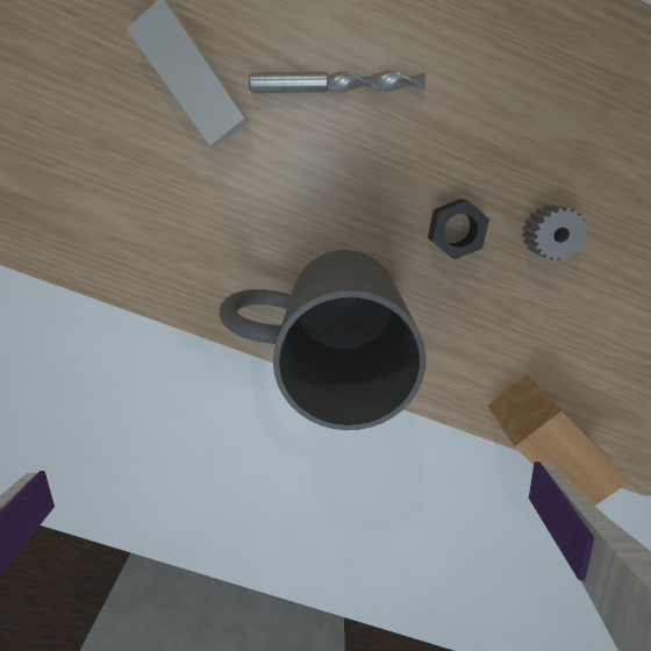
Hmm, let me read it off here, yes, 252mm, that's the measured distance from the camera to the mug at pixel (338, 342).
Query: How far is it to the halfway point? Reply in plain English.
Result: It works out to 126mm.
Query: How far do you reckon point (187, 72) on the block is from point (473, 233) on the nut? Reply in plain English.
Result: I get 153mm.
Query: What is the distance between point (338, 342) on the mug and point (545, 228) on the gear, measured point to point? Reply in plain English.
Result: It comes to 119mm.
